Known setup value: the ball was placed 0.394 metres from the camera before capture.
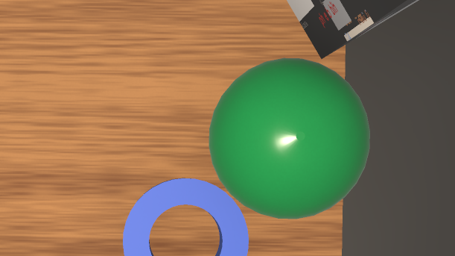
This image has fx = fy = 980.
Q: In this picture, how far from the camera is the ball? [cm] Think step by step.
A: Depth ≈ 39.4 cm (as stated)
So the depth is 39.4 cm.
